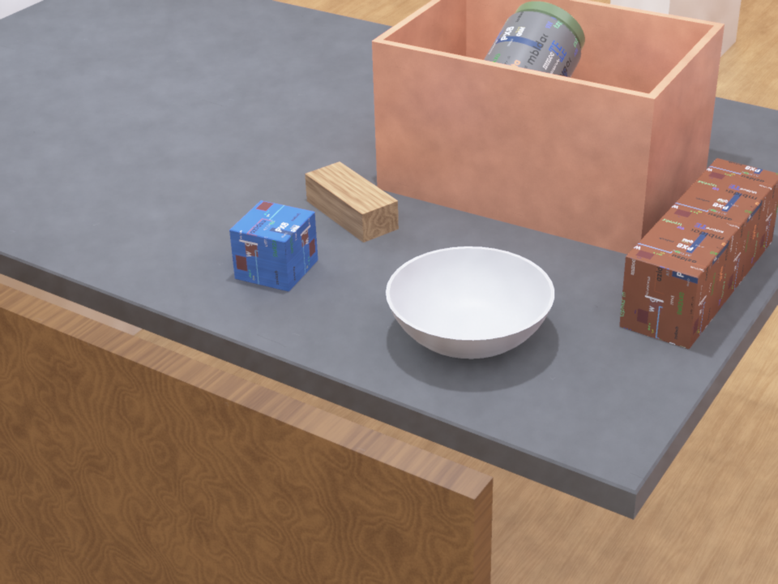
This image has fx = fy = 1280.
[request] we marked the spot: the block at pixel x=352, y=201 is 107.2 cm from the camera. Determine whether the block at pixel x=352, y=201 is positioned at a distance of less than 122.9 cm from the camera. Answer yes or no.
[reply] Yes.
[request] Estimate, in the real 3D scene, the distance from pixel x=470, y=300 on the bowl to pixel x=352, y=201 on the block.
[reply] I get 15.4 cm.
